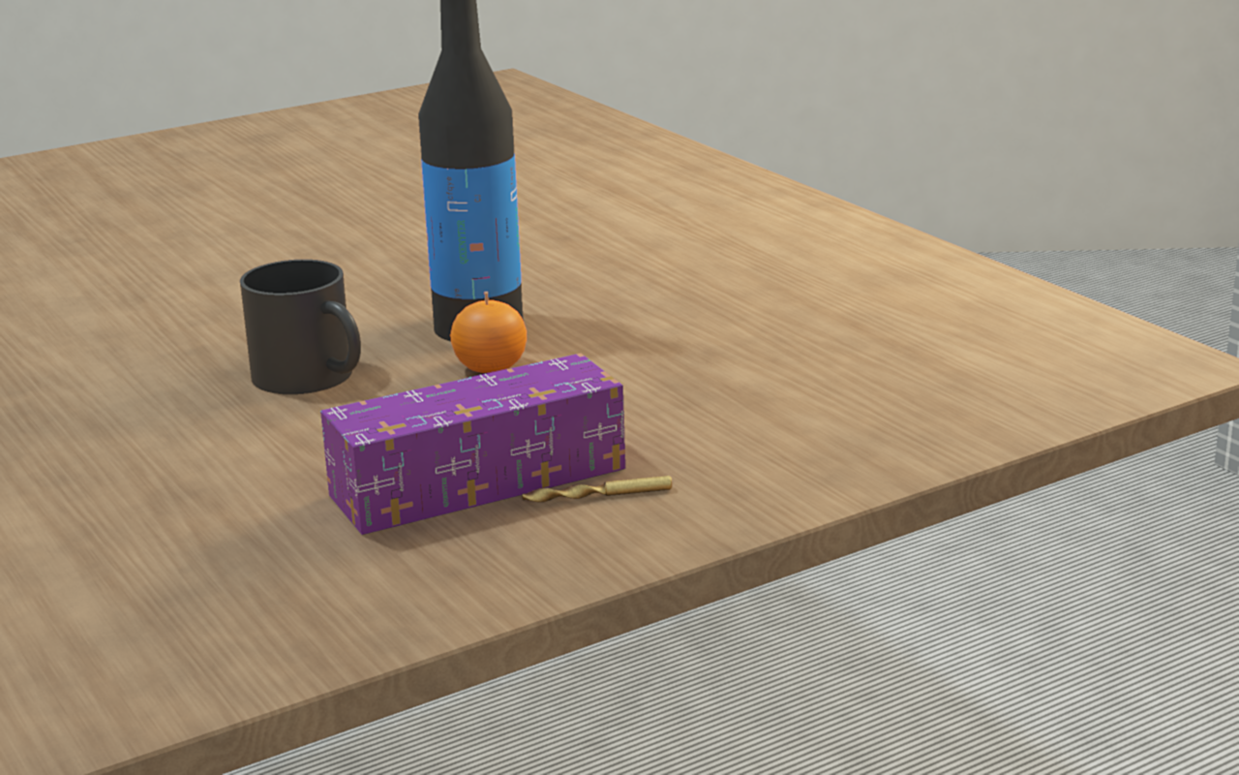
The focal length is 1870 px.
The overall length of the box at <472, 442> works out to 0.2m.
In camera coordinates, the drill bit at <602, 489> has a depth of 1.3m.
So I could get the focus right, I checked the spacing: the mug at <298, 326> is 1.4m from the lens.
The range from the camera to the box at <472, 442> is 1.2m.
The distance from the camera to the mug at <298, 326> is 1.4m.
